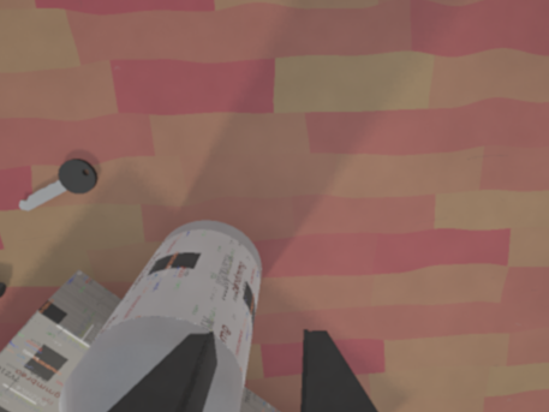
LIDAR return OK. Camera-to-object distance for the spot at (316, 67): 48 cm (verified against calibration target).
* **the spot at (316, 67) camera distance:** 48 cm
